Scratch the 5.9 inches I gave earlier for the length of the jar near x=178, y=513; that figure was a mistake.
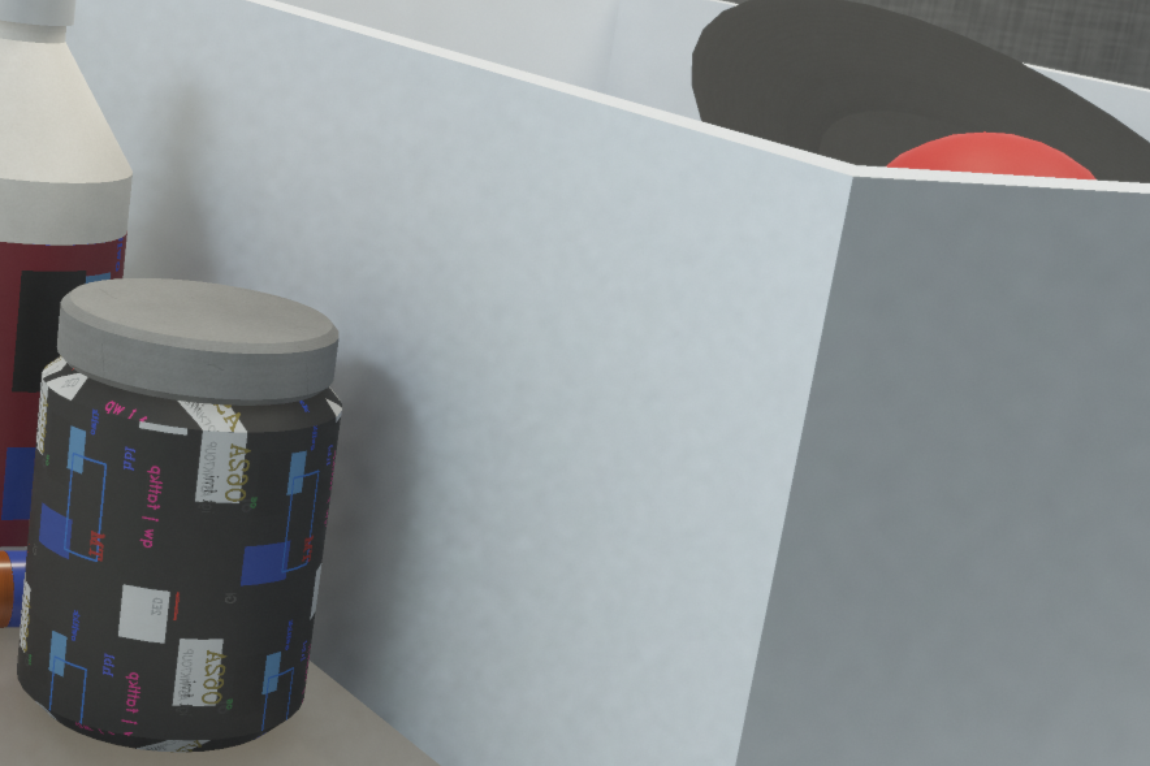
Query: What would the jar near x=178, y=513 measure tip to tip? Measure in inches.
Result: roughly 4.6 inches
